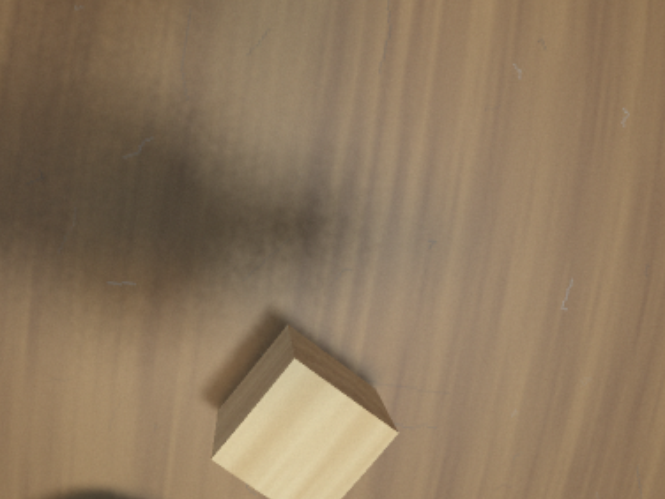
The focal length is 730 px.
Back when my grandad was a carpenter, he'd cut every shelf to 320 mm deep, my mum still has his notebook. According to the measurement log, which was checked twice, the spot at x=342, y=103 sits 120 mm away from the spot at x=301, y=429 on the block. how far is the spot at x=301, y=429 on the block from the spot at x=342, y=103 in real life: 120 mm
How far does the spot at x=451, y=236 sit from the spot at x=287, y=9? It comes to 107 mm.
